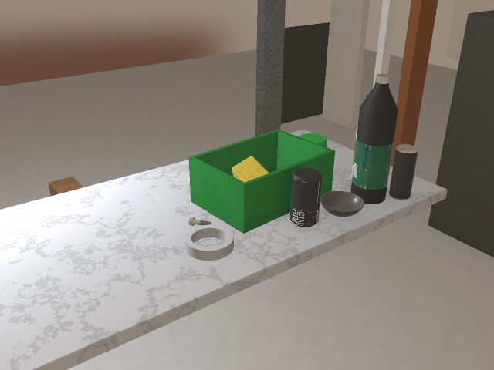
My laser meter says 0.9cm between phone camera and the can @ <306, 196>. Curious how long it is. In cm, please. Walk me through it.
0.9cm can't be right, so I'll go by the picture.
Depth ≈ 115.0 cm
Edges: (304, 227), (307, 168)
Size in the image = √((307 − 304)² + (227 − 168)²) = 59 px
Focal length ≈ 510 px
Physical size = depth × size in the image / focal length = 115.0 × 59 / 510 = 13.3 cm
